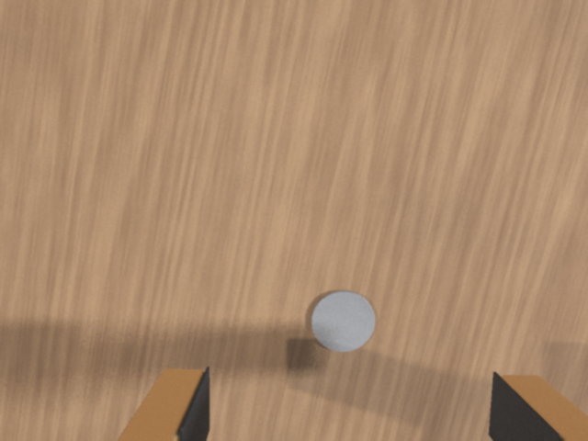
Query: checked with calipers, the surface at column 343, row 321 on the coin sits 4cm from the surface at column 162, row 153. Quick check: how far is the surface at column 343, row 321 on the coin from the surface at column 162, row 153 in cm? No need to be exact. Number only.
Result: 4
